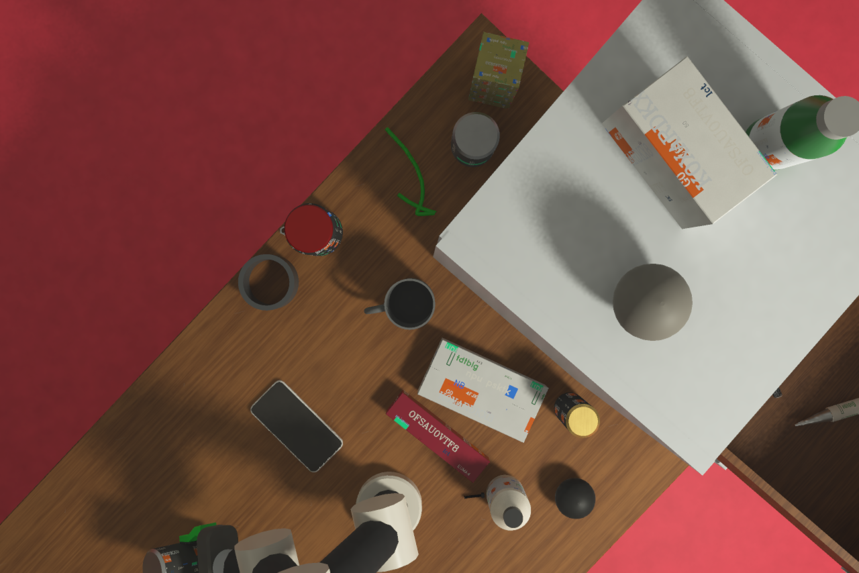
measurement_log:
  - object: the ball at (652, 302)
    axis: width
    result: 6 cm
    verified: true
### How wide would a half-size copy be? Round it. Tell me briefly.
Going by the figure you gave, it's 3 cm.

